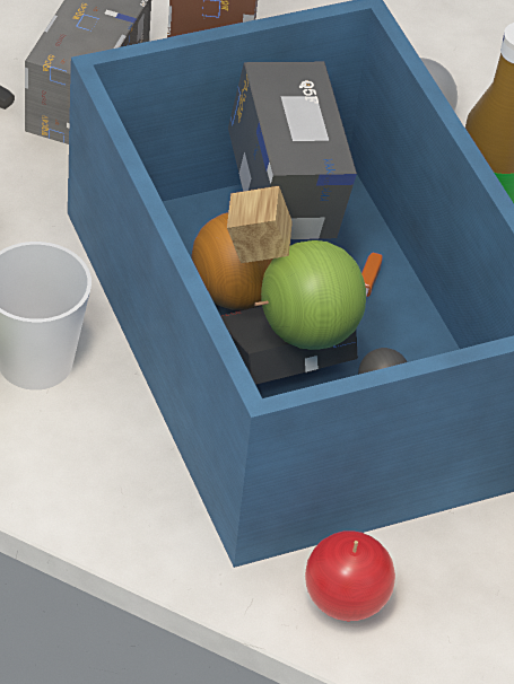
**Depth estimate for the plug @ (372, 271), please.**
6.2 ft

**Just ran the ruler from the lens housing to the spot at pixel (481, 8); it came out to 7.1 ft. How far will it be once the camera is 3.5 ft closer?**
3.6 ft

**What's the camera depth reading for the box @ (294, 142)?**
5.9 ft

